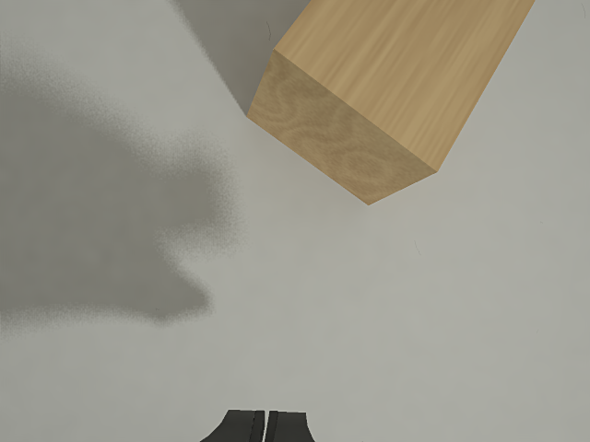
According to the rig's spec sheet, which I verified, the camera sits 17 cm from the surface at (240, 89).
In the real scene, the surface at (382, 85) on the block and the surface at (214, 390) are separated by 11 cm, point to point.
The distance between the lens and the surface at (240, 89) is 17 cm.
